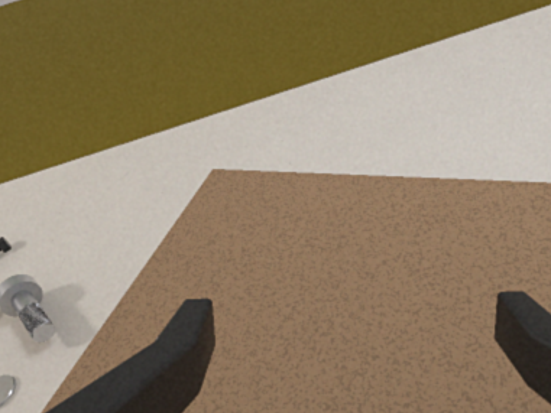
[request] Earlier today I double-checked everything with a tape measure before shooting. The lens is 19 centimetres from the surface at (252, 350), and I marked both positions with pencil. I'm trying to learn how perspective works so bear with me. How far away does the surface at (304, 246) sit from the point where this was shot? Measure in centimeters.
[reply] Depth: 22.1 cm.
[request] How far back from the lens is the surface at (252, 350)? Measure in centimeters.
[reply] That's 19 cm.
